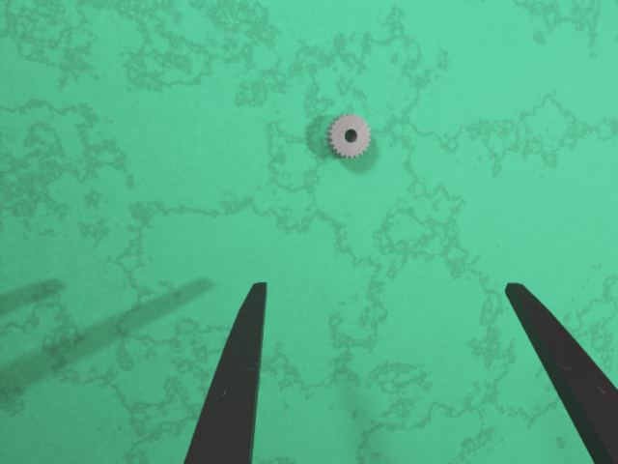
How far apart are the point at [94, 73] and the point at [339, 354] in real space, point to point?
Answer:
189 mm
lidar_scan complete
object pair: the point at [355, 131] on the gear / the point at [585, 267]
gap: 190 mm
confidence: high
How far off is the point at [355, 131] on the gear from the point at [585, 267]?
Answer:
190 mm
